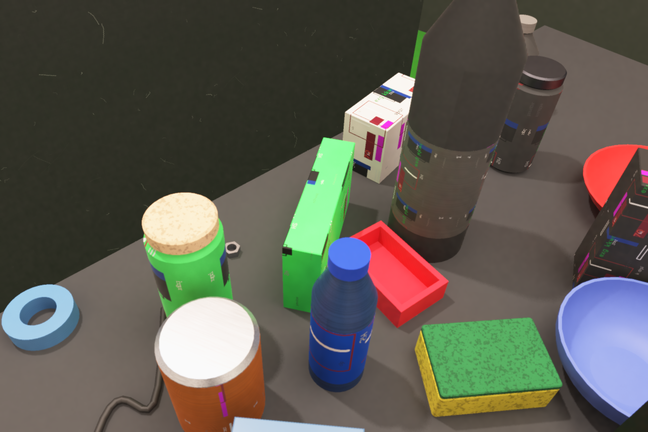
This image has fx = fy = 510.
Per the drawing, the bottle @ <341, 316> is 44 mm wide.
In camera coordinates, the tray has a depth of 494 mm.
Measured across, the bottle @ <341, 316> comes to 44 mm.
